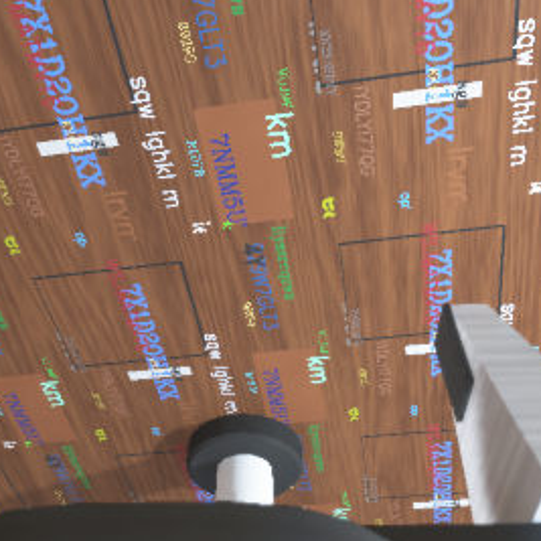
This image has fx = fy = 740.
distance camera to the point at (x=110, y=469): 24 inches.
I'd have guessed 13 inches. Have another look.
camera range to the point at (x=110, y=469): 24 inches.
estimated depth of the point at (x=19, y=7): 14 inches.
